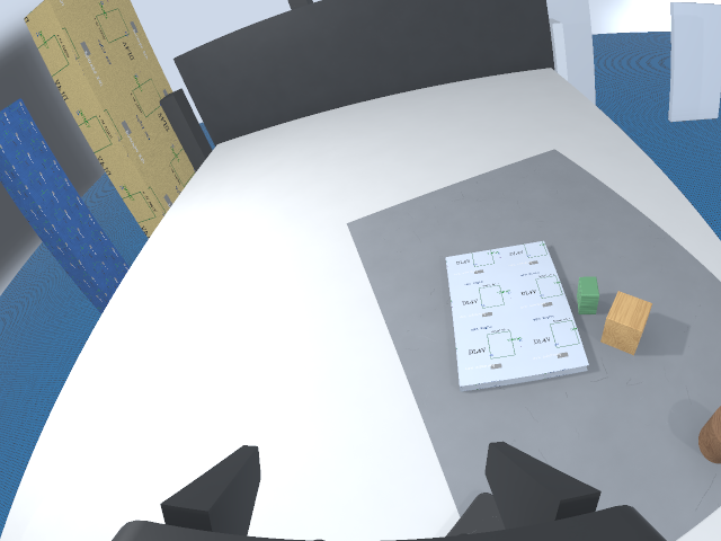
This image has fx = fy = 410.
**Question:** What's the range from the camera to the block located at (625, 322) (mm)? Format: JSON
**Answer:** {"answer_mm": 365}

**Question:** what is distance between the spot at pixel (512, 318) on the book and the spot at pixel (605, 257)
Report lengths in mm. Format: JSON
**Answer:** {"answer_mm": 173}

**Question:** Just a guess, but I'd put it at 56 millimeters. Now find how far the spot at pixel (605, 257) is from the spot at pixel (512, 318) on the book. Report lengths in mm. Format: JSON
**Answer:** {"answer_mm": 173}

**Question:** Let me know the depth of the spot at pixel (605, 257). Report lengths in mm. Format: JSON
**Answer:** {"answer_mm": 489}

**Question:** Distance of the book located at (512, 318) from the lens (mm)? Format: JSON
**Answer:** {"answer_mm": 455}

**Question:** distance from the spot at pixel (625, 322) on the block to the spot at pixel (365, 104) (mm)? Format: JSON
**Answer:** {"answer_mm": 1002}

